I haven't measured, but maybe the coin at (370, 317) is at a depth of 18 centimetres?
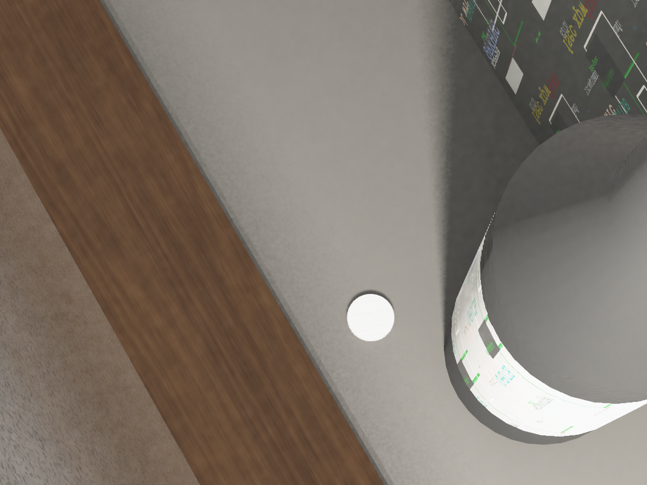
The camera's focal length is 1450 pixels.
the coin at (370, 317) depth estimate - 57.3 centimetres.
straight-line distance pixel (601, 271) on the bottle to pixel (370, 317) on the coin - 23 centimetres.
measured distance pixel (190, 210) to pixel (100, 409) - 53.2 centimetres.
